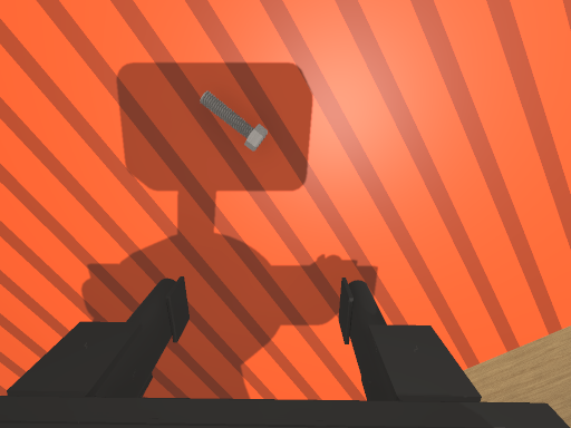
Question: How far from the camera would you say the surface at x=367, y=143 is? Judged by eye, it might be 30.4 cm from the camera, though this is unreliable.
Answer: 11.6 cm.

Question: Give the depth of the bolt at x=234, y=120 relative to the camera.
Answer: 10.6 cm.

